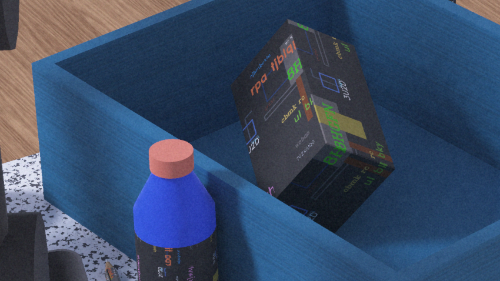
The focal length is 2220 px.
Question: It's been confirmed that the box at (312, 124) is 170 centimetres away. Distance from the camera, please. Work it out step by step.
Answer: Depth = 170.0 cm (as stated)
So the depth is 170.0 cm.
